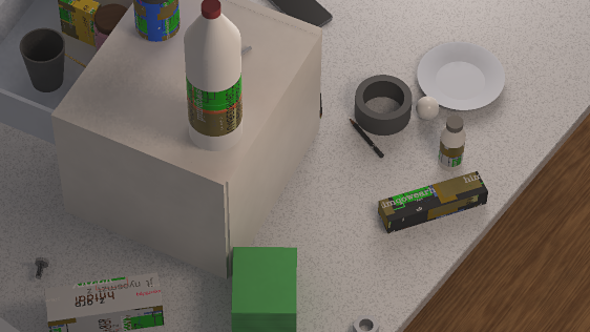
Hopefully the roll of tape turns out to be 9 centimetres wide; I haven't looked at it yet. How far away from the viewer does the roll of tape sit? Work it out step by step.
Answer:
Actual span ≈ 10.1 cm
Opposite edges: (355, 103), (411, 106)
Span in the image = √((411 − 355)² + (106 − 103)²) = 56 px
Focal length ≈ 1870 px
Depth = focal length × actual span / span in the image = 1870 × 10.1 / 56 = 337.3 cm
